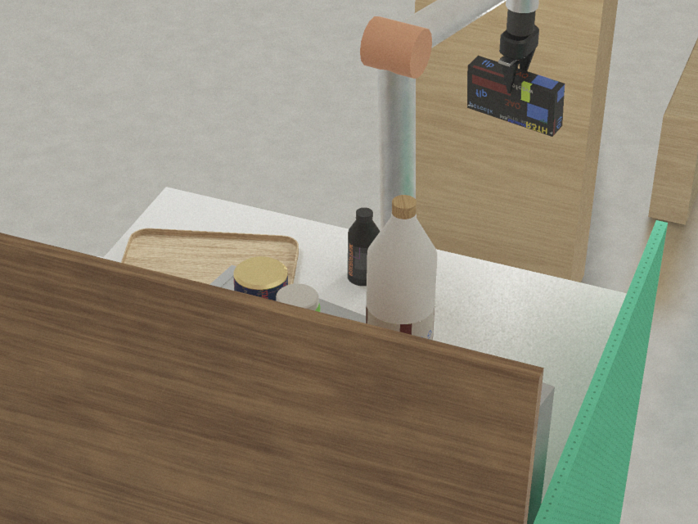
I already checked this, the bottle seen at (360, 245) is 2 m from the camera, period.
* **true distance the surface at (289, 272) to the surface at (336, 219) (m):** 1.2
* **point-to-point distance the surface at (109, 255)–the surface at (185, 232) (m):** 0.1
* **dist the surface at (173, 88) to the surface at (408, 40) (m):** 2.1
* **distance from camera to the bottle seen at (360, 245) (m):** 2
